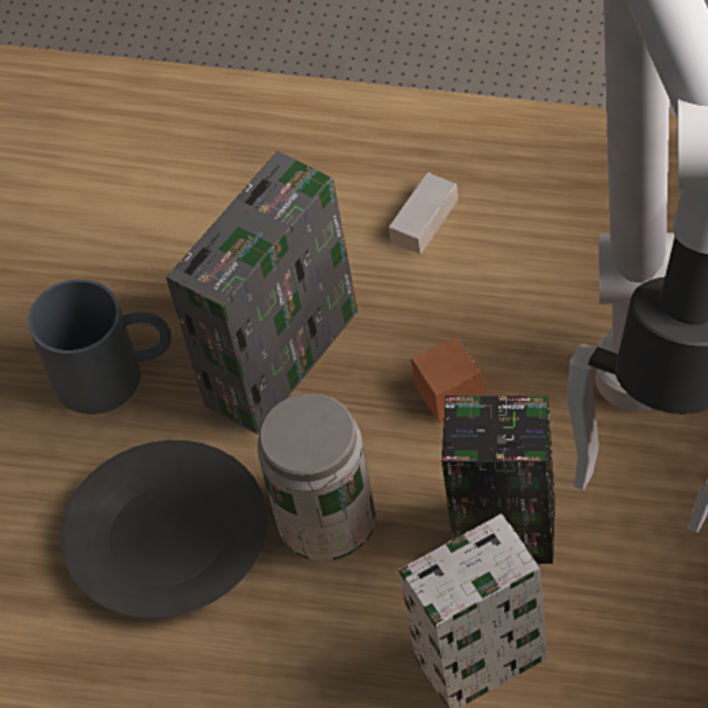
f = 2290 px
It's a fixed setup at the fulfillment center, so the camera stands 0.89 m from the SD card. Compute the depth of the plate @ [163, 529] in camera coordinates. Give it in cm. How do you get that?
Real span ~ 17.5 cm
Edges: (61, 529), (265, 529)
Apparent span = 265 - 61 = 204 px
Depth = focal length * real span / apparent span = 2290 * 17.5 / 204 = 196.4 cm
